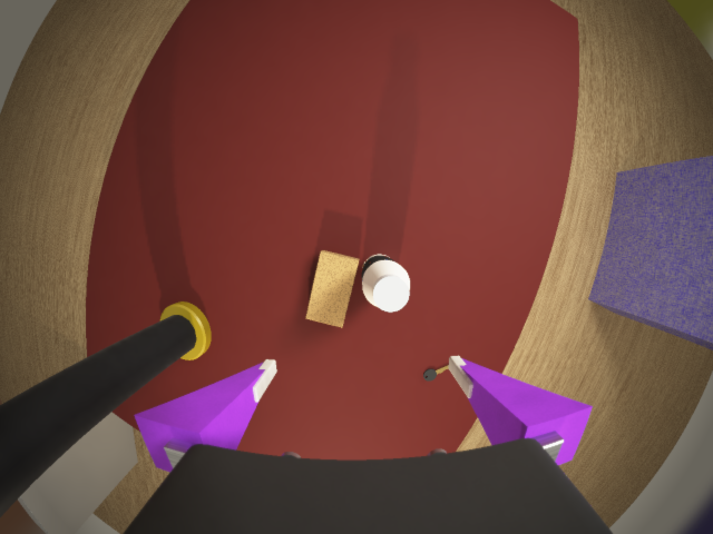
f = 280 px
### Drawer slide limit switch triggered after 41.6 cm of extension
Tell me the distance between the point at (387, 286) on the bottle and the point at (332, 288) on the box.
Estimated: 12.5 cm.

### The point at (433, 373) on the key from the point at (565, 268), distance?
Roughly 115.1 cm.

